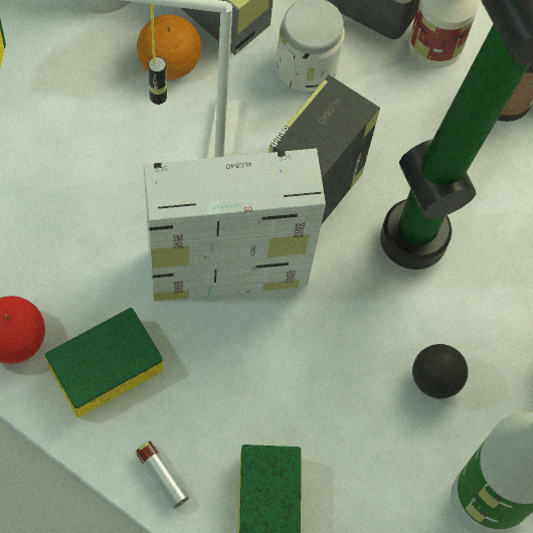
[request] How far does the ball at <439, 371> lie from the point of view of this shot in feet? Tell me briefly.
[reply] The ball at <439, 371> sits 4.5ft from the camera.
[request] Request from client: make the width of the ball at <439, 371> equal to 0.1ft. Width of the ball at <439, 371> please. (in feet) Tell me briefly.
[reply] For the ball at <439, 371>, the width is 0.2ft.
